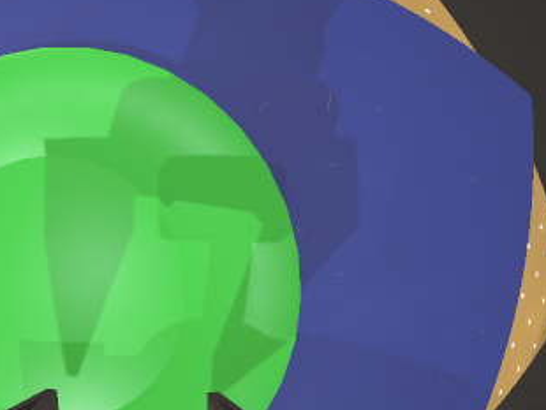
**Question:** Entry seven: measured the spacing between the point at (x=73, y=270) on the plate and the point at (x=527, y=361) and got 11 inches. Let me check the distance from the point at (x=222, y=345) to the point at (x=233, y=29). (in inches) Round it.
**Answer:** 5 inches

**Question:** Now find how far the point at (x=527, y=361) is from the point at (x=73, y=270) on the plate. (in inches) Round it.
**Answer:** I get 11 inches.

